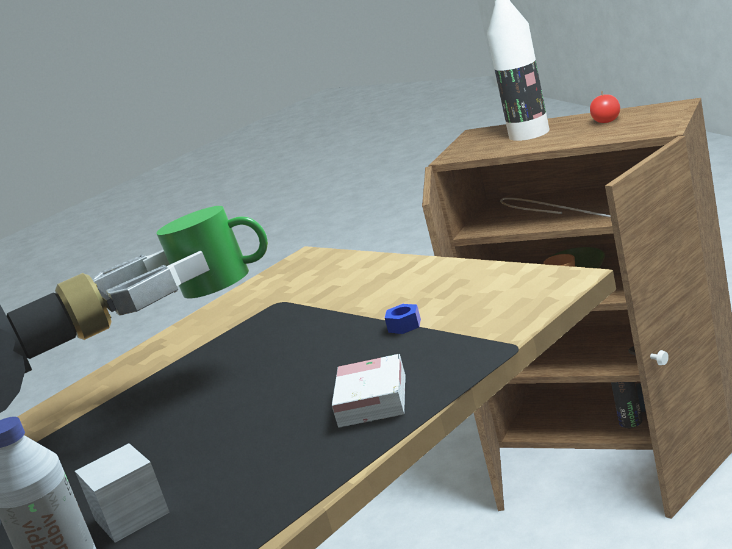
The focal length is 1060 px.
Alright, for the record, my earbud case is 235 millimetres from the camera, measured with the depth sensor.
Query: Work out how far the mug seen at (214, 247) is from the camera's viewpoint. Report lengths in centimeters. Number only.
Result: 122.6
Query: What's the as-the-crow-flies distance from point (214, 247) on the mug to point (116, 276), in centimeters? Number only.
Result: 13.4
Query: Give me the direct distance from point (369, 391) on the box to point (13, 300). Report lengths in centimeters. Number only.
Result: 381.9
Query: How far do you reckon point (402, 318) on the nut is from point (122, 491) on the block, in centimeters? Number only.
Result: 41
